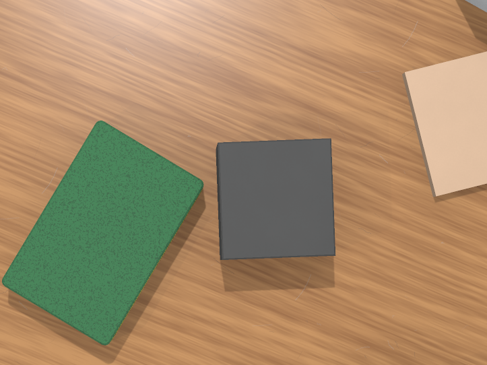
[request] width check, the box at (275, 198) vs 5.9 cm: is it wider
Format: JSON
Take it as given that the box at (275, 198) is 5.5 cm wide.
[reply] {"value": false}
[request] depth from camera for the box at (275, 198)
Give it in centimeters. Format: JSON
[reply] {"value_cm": 49.4}
